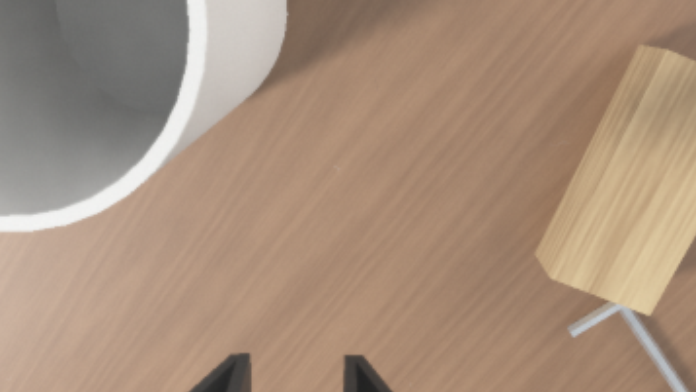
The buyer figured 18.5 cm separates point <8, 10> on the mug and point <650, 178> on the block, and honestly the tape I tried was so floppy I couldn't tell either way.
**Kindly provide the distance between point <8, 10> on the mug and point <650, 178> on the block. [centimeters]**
approx. 20.1 cm

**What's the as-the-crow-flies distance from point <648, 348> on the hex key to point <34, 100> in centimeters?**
approx. 22.5 cm

